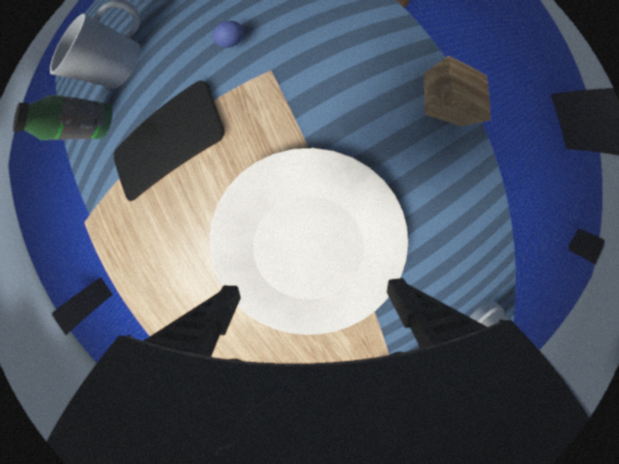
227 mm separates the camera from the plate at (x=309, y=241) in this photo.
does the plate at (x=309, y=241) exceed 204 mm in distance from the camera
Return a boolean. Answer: True
